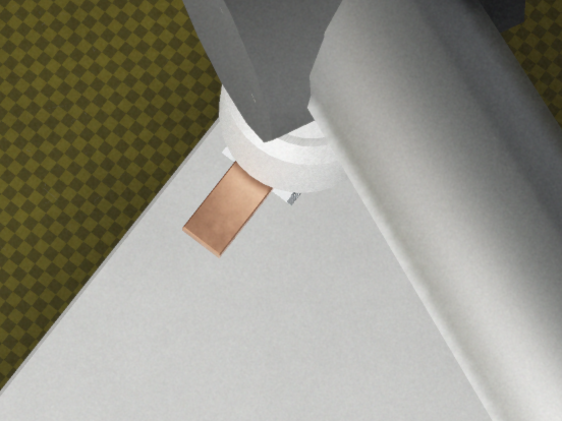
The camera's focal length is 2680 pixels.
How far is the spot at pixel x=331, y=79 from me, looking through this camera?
Around 71.1cm.
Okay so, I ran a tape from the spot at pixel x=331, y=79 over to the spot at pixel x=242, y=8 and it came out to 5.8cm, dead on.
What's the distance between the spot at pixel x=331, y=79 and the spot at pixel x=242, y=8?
Straight line: 5.8cm.
